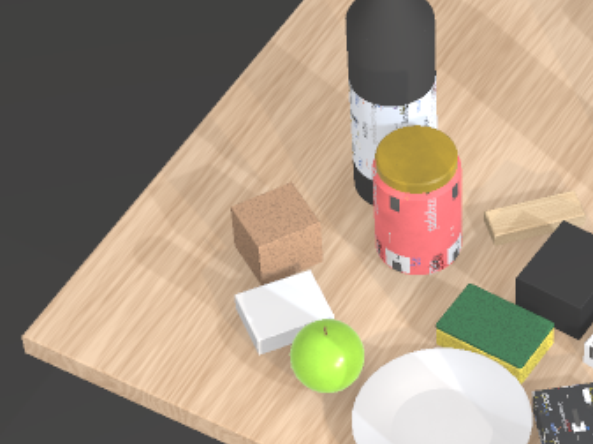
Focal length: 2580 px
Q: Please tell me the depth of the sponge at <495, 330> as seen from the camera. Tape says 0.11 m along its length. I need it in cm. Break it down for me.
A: Physical span ≈ 11.0 cm (your figure)
Endpoints: (447, 310), (542, 356)
Span in the image = √((542 - 447)² + (356 - 310)²) = 106 px
Distance from the camera = focal length · physical span / span in the image = 2580 · 11.0 / 106 = 267.7 cm
